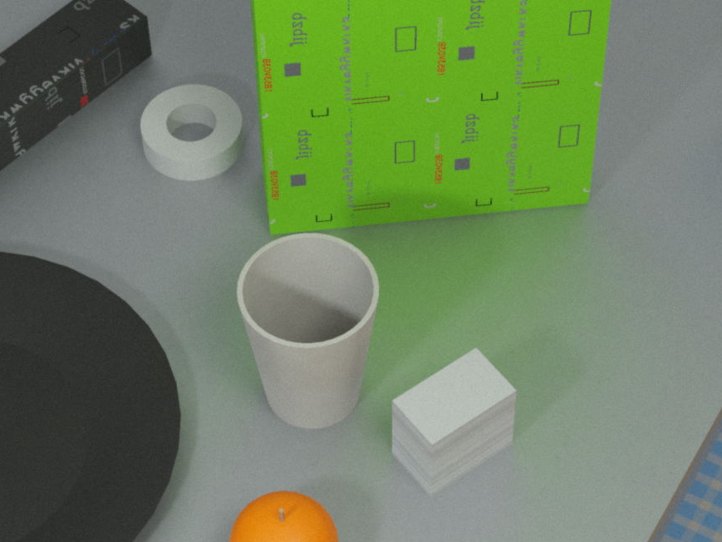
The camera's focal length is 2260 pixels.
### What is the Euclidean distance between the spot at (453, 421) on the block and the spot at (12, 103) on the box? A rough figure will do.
0.4 m

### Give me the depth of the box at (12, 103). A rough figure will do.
1.4 m

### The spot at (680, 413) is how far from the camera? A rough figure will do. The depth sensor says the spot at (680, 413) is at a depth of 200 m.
That 200 m doesn't fit this picture. I'd estimate 1.3 m.

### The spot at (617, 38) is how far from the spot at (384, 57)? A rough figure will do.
0.3 m

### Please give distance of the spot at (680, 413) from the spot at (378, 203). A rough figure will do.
0.2 m

